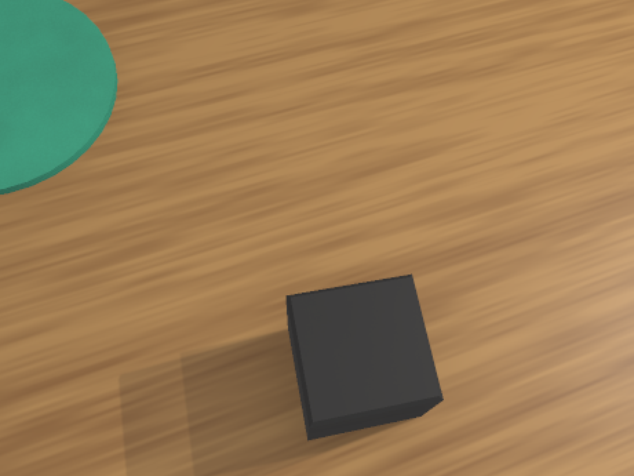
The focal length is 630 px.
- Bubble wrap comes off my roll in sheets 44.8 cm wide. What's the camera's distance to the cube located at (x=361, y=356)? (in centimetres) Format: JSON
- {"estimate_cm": 19.8}
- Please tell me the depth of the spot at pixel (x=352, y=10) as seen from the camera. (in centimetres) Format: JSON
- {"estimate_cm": 30.9}
